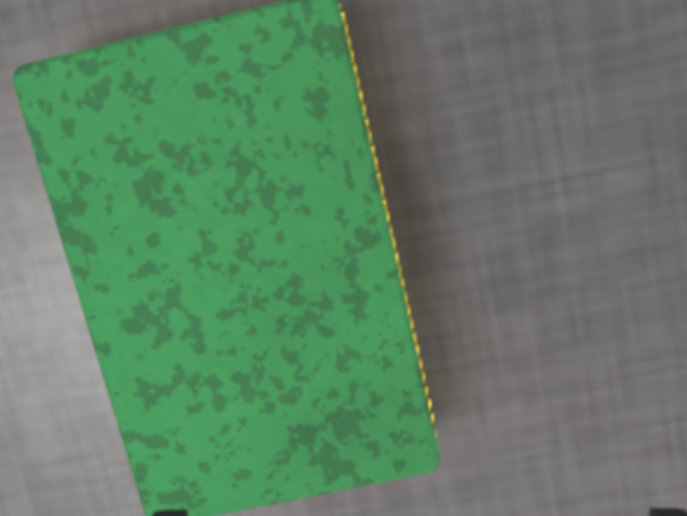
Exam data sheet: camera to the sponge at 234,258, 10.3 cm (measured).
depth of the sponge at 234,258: 10.3 cm.
